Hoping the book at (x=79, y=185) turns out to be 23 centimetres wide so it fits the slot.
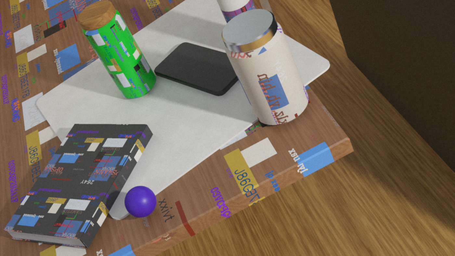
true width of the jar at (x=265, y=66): 7 centimetres
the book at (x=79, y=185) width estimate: 20 centimetres
